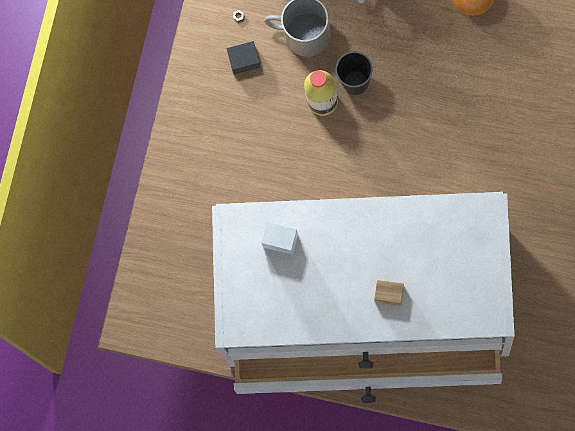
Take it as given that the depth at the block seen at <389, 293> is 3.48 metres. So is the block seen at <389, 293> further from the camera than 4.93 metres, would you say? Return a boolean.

False

